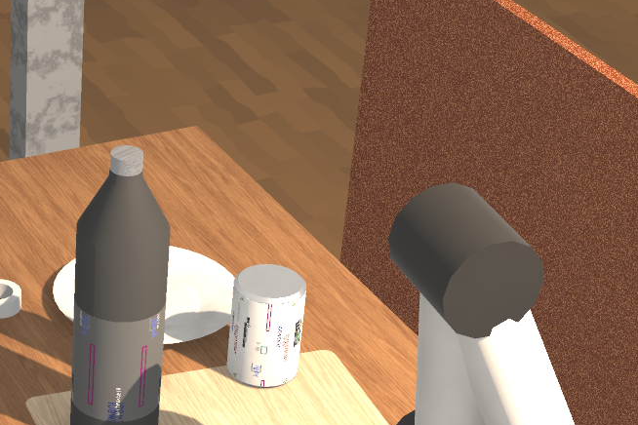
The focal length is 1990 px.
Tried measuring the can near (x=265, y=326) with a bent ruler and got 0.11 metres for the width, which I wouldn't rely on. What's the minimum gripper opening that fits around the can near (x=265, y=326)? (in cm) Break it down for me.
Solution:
Distance ~ 202.3 cm
Edge pixels: (230, 322), (302, 329)
Size in the image = sqrt((302 - 230)**2 + (329 - 322)**2) = 72 px
Real size = distance * size in the image / focal length = 202.3 * 72 / 1990 = 7.3 cm
